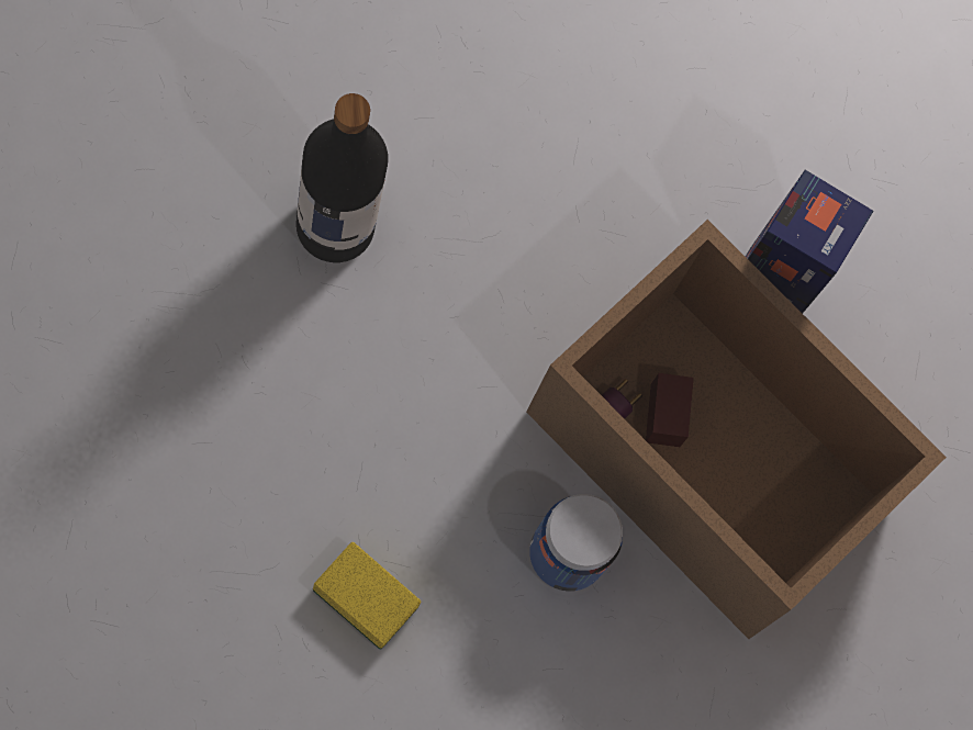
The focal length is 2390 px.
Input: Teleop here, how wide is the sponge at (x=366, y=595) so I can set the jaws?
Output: 0.06 meters.
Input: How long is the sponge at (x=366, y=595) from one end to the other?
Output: 0.08 meters.
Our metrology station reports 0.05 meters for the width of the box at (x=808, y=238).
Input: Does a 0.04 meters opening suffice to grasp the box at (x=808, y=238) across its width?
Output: No.
